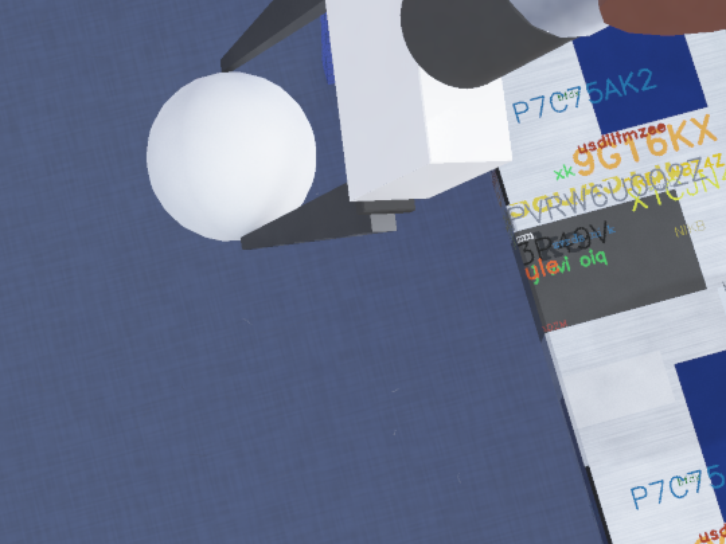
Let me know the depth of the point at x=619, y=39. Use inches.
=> 50.3 inches
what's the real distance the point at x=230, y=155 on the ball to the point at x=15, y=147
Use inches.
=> 49.3 inches
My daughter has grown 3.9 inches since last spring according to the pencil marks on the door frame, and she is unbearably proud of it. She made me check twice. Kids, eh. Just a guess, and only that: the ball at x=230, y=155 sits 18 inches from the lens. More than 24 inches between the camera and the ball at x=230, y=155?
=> yes
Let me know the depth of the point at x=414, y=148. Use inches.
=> 30 inches
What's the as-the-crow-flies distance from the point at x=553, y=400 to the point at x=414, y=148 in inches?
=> 52.3 inches
